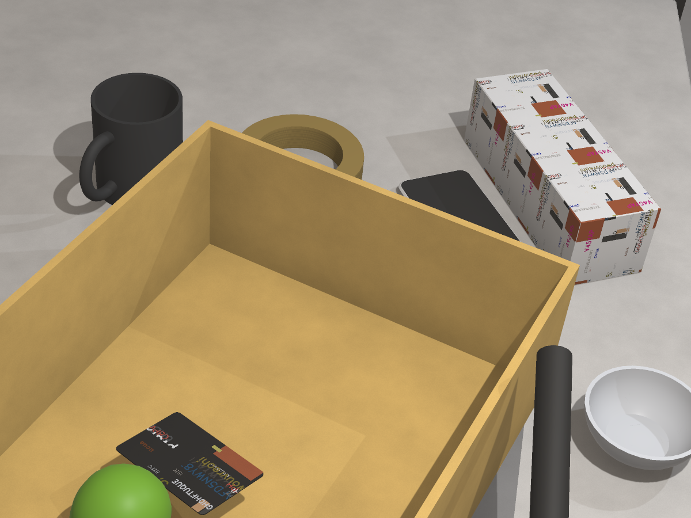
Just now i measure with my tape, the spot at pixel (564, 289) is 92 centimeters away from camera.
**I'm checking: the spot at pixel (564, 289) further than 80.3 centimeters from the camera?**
yes

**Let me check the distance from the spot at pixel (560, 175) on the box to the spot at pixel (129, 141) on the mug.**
approx. 38.4 centimeters

